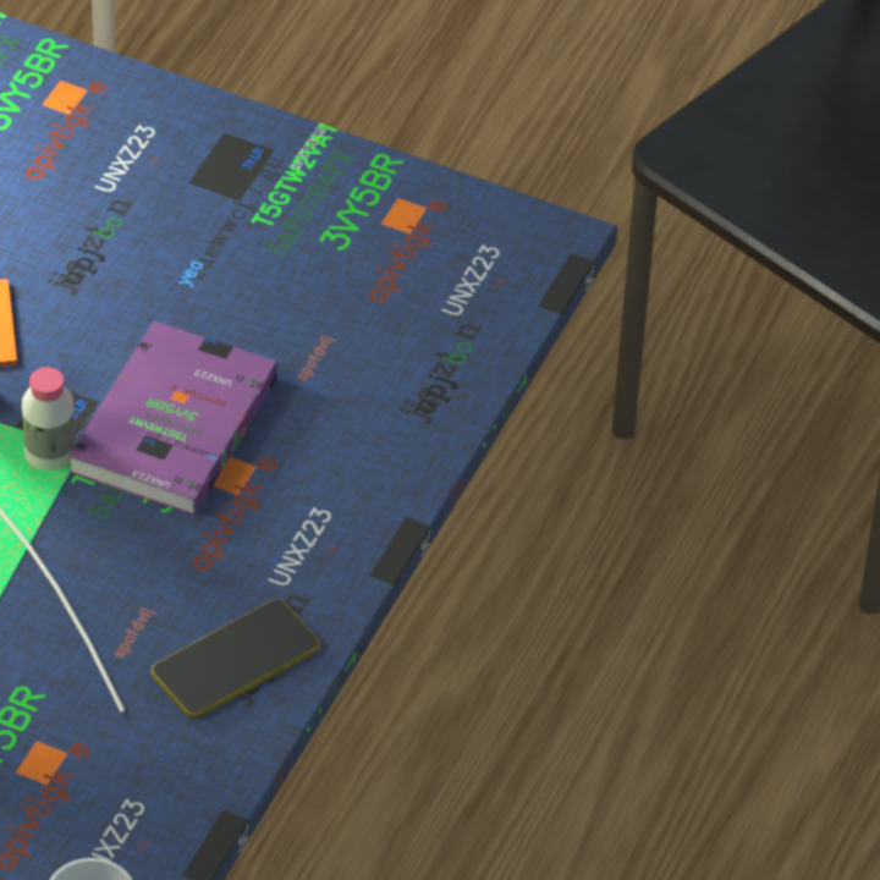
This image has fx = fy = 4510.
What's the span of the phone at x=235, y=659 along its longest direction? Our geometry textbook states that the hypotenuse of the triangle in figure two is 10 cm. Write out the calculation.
Distance from the camera ~ 393.9 cm
Edge pixels: (169, 695), (303, 621)
Size in the image = sqrt((303 - 169)**2 + (695 - 621)**2) = 153 px
True size = distance from the camera * size in the image / focal length = 393.9 * 153 / 4510 = 13.4 cm
